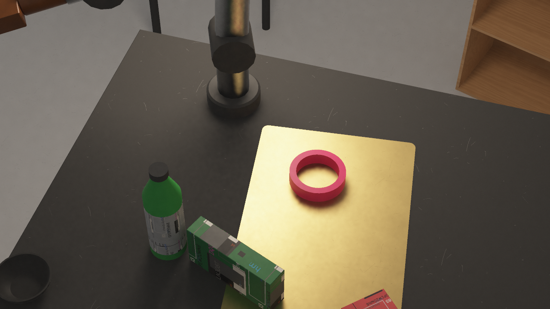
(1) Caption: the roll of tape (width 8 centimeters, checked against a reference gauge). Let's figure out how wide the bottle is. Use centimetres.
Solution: 5 centimeters
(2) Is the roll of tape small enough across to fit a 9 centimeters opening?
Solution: yes
